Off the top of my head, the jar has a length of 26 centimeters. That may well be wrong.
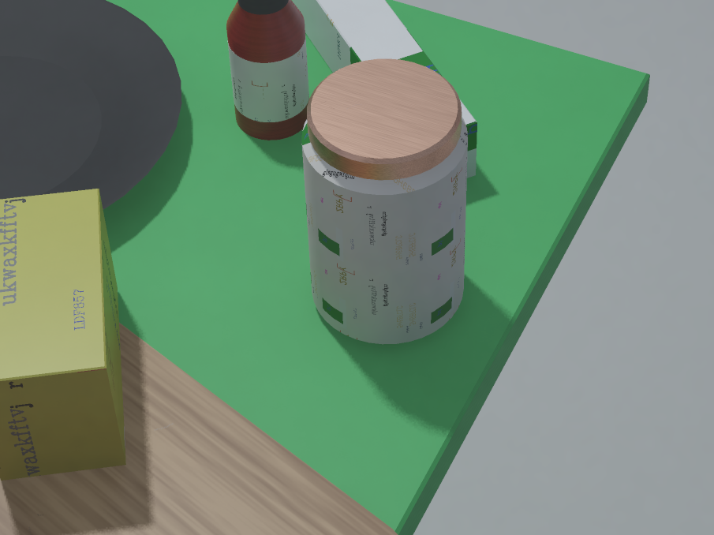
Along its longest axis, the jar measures 16 centimeters.
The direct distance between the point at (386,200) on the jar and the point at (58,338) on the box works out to 17 centimeters.
